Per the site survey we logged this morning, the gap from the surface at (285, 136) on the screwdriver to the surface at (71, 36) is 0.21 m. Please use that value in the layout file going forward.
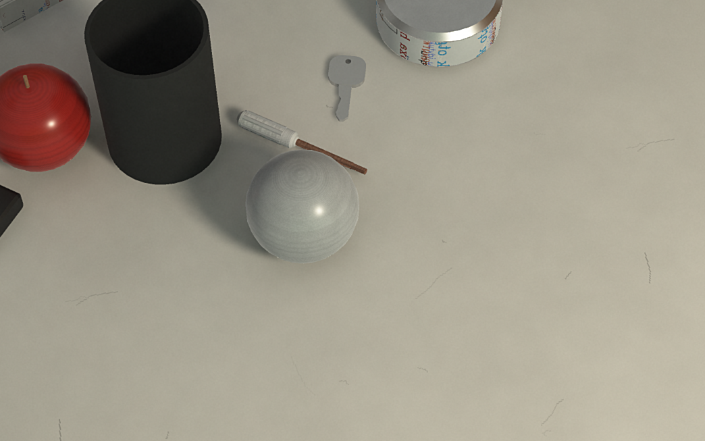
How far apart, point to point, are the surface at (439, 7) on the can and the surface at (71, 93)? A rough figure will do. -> A straight line from the surface at (439, 7) on the can to the surface at (71, 93) would be 0.3 m long.
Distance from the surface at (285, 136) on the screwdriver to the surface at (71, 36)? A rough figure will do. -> A string stretched from the surface at (285, 136) on the screwdriver to the surface at (71, 36) would measure 0.21 m.
